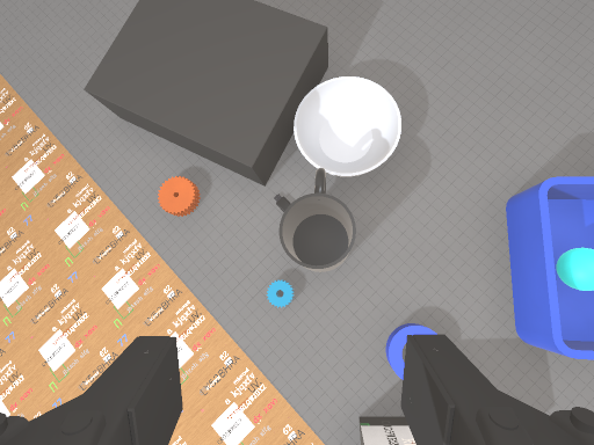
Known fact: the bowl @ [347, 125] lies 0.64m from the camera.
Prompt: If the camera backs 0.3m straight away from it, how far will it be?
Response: 0.94m.

